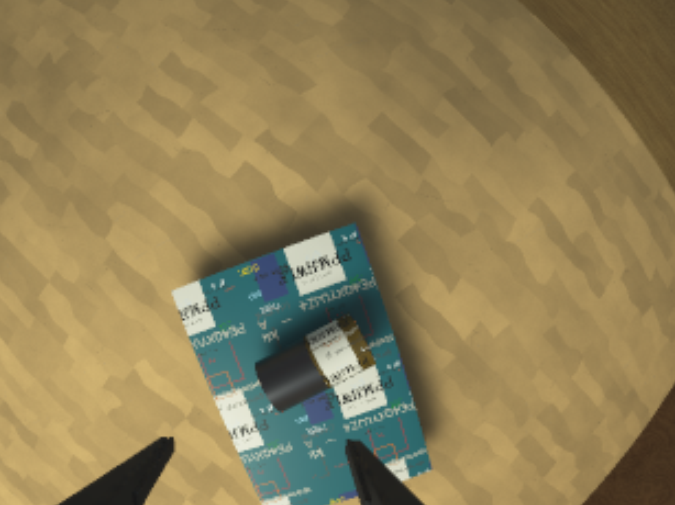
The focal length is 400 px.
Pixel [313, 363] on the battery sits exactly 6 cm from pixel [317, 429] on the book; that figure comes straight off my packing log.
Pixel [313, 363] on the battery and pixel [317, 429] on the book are 6 cm apart.
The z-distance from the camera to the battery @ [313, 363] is 20 cm.
